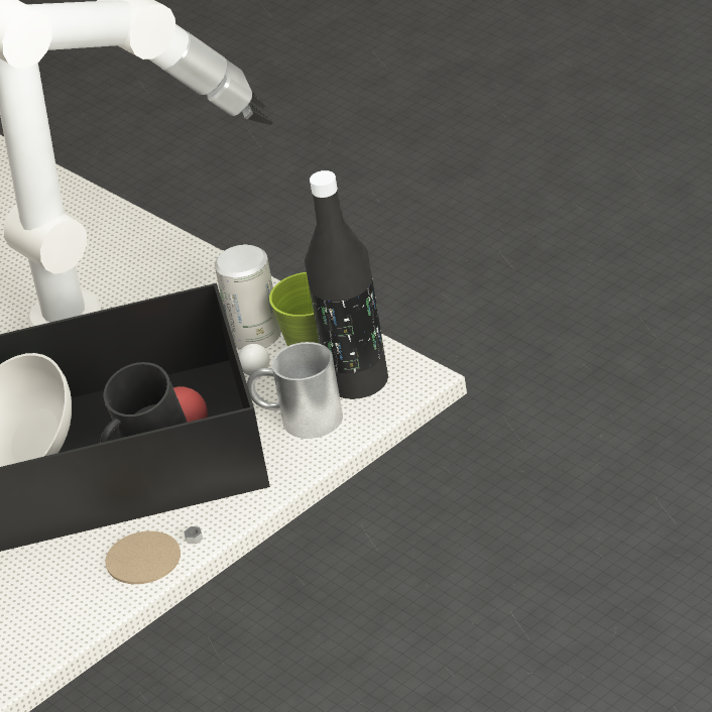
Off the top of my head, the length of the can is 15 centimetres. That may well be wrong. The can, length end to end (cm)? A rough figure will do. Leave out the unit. 12
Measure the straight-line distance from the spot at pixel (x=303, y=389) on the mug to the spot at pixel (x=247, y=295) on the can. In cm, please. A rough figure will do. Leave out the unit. 19
